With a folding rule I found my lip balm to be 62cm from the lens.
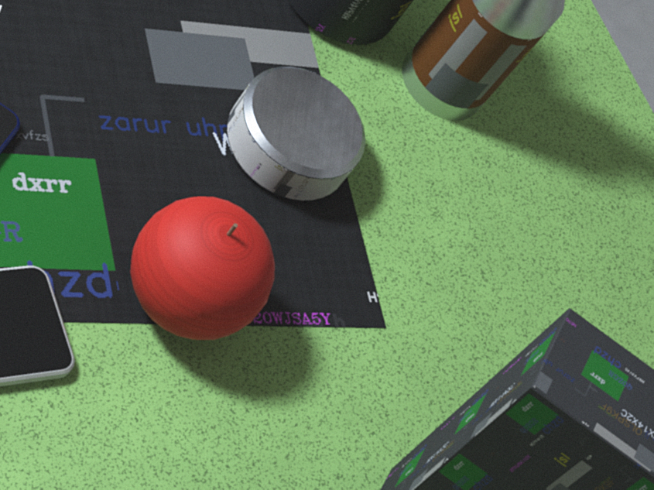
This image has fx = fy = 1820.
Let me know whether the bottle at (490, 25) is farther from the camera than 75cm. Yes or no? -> yes
